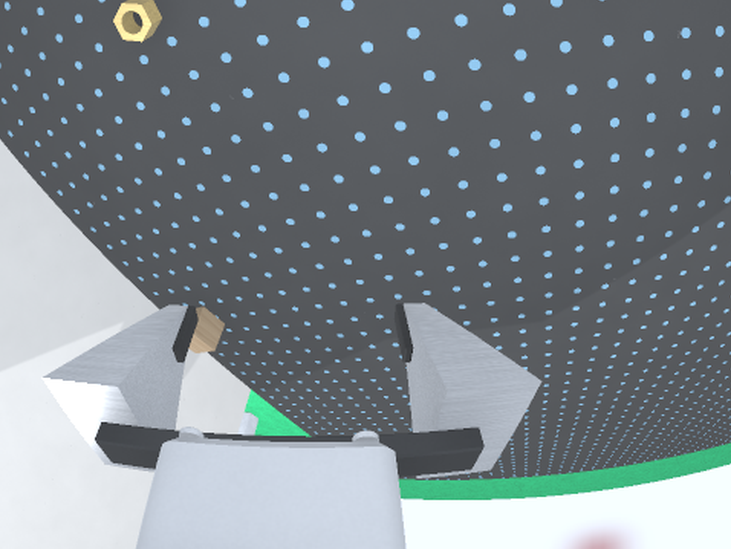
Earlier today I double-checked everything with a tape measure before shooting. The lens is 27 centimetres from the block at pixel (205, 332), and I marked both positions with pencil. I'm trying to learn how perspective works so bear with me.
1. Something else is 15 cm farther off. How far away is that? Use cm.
42 cm
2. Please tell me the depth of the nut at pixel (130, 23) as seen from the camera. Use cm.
about 11.9 cm
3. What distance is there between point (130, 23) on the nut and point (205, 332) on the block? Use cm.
about 20.8 cm
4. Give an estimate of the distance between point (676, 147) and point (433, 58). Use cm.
about 11.2 cm
